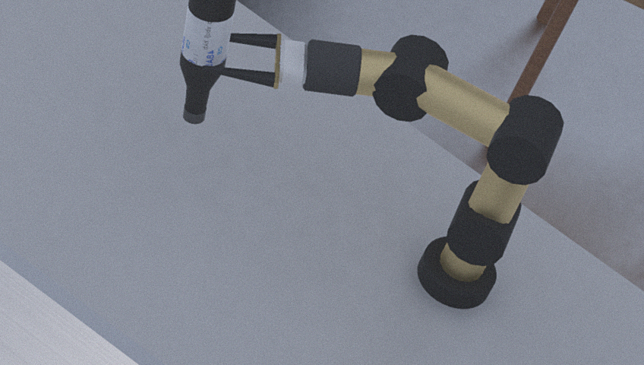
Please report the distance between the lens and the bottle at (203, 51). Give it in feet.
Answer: 11.2
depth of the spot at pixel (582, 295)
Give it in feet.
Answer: 11.9
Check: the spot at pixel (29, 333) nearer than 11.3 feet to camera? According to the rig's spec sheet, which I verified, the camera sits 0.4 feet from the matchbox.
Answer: yes
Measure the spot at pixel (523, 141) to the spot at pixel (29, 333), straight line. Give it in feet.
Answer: 2.9
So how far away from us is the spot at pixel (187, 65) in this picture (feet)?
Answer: 11.3
